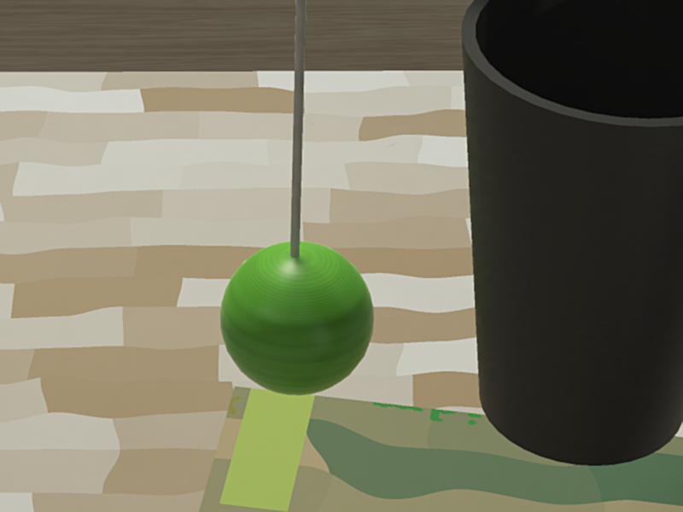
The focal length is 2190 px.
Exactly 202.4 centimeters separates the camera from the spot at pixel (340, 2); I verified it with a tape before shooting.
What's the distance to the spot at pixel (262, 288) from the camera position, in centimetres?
Roughly 46.2 centimeters.
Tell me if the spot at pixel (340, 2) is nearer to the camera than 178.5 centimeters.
No.
